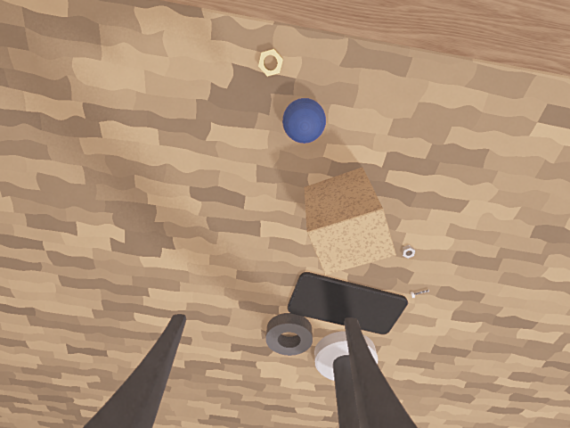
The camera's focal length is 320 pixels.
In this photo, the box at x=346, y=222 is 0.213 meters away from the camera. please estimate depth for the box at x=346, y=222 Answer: 0.213 meters
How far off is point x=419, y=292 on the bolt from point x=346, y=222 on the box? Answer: 0.173 meters
